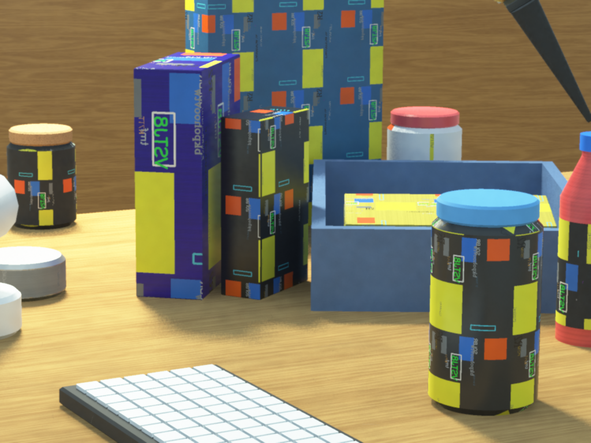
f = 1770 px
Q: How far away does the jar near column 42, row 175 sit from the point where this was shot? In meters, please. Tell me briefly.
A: The camera is 1.91 meters from the jar near column 42, row 175.
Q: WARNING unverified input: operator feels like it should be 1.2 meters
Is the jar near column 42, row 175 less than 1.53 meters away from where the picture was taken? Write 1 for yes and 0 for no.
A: 0
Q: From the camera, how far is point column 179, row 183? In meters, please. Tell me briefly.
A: I'd estimate 1.6 meters.
